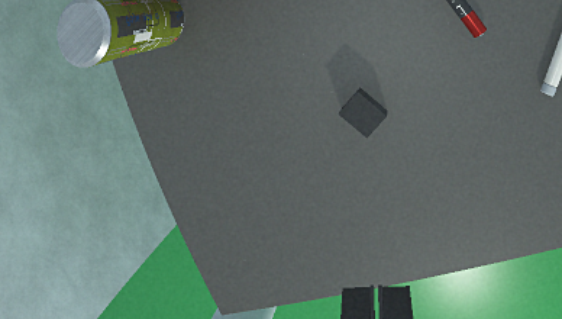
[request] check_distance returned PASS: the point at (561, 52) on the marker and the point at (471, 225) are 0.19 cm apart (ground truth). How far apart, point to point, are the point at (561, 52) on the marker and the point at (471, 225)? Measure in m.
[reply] Roughly 0.194 meters. The 0.19 cm figure must have the wrong number or unit.
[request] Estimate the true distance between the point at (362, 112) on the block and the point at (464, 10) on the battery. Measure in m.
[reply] about 0.126 meters
